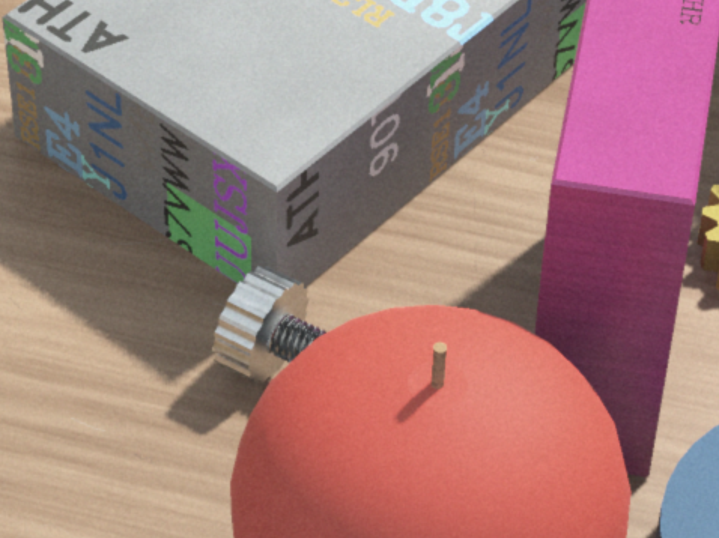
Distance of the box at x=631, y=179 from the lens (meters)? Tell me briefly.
0.489 metres or so.

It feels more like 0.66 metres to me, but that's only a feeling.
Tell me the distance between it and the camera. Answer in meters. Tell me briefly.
It's 0.489 metres away.

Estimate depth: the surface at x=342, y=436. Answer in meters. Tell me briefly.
Looks like 0.468 metres.

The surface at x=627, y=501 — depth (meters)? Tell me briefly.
About 0.49 metres from the camera.

